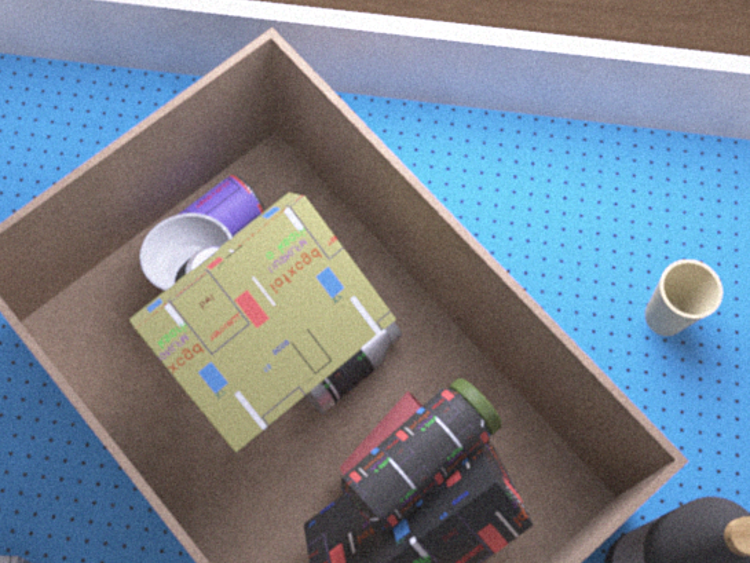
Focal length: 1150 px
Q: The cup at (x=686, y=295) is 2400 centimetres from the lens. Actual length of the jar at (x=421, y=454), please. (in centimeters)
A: ~15.4 centimetres
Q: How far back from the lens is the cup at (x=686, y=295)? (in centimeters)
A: It looks closer to 130.4 centimetres, so I'd double-check that 2400 centimetres.
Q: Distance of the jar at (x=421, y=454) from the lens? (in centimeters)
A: ~105 centimetres
